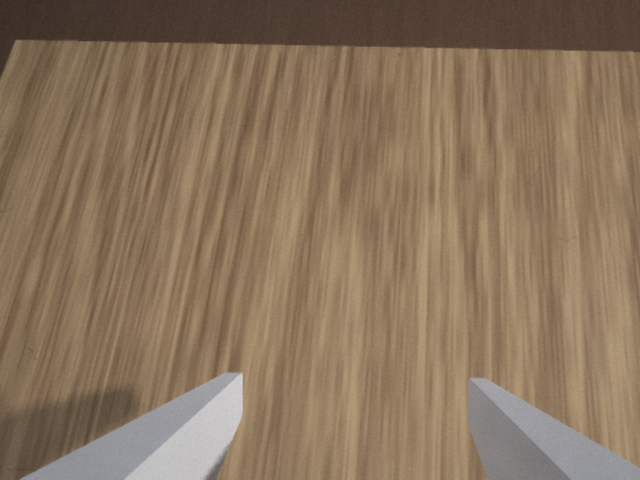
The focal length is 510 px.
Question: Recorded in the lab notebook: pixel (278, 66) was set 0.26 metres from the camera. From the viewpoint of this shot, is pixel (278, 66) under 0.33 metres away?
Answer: yep

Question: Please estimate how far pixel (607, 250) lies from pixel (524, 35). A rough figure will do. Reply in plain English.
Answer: 0.99 metres

